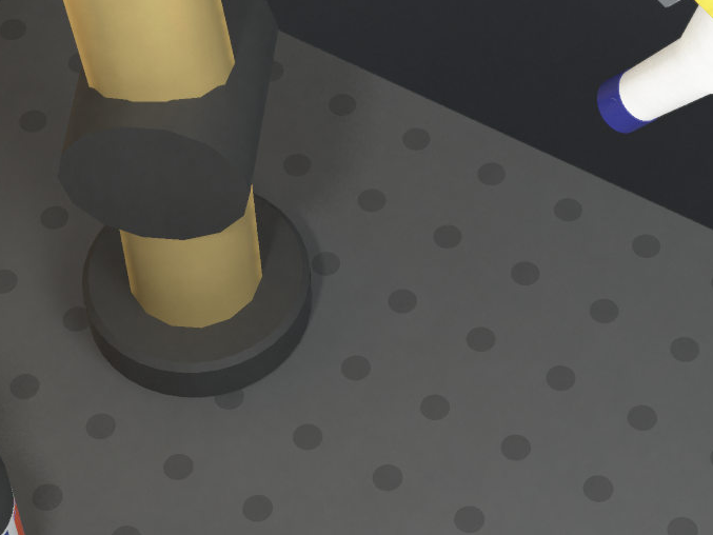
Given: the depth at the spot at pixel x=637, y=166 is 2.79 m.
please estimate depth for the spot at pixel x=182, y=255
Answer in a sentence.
The spot at pixel x=182, y=255 sits 1.6 m from the camera.
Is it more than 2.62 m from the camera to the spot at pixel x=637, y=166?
yes
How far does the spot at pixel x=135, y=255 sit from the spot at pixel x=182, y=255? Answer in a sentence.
Between the spot at pixel x=182, y=255 and the spot at pixel x=135, y=255, the distance is 0.04 m.
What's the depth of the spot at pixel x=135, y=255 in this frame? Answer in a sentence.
The z-distance from the camera to the spot at pixel x=135, y=255 is 1.62 m.
